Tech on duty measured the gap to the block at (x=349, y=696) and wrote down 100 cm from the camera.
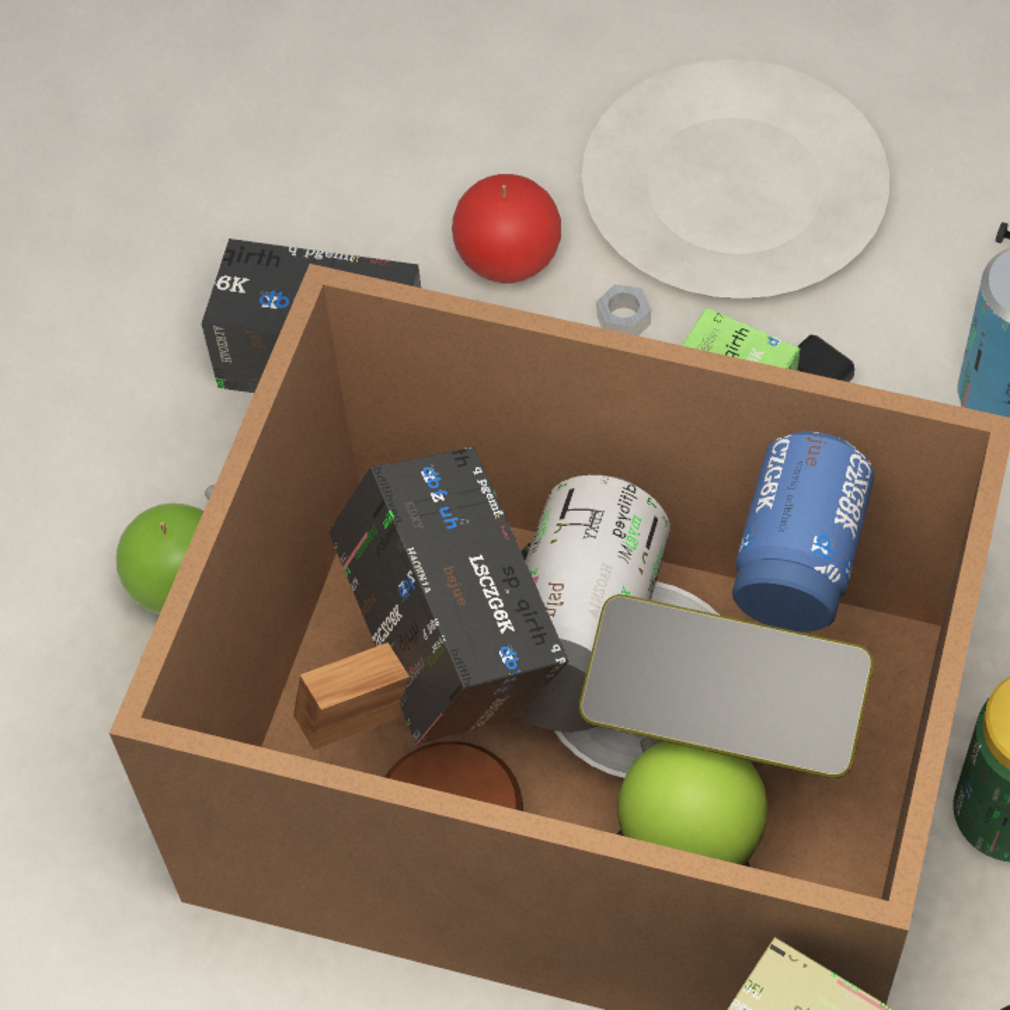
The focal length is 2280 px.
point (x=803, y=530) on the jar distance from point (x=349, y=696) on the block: 21.3 cm
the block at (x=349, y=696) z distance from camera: 100 cm
